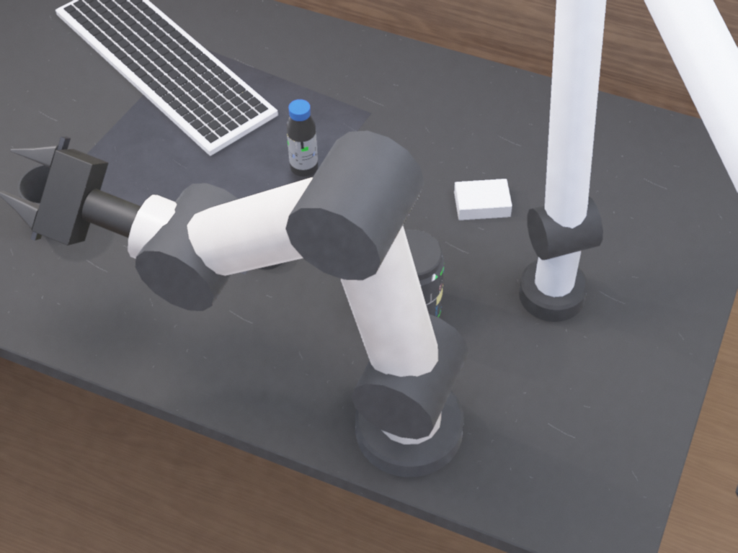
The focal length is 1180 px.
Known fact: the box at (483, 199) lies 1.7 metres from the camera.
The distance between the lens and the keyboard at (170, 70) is 1.884 metres.
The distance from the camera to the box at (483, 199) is 1.7 metres.
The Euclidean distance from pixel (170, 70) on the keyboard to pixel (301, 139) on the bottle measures 0.314 metres.
